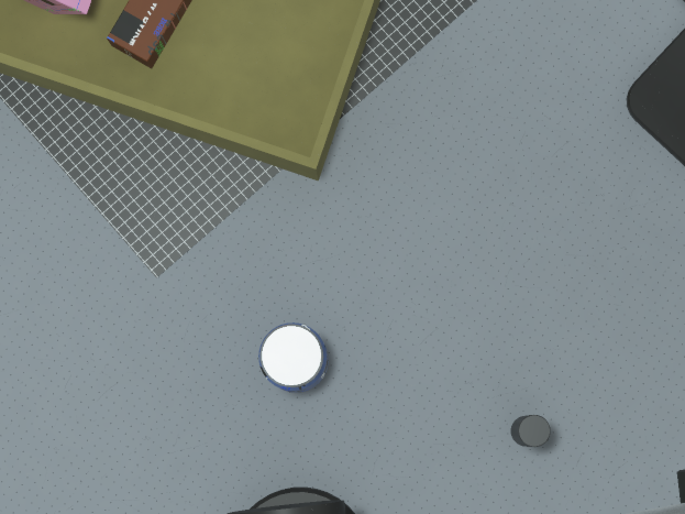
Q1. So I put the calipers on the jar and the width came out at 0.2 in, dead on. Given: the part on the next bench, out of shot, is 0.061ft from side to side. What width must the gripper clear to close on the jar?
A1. 0.2 in can't be right. It looks like about 0.2ft.

